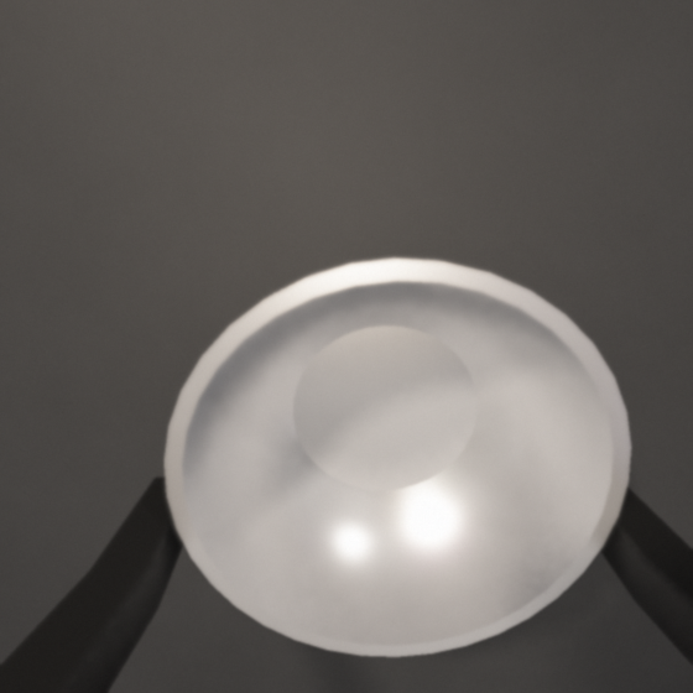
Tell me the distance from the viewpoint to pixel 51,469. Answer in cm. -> 12.8 cm.
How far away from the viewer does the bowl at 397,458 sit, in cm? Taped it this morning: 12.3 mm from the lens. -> It looks closer to 12.3 cm, so I'd double-check that 12.3 mm.
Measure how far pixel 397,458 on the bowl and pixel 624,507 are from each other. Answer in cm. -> 4.7 cm.
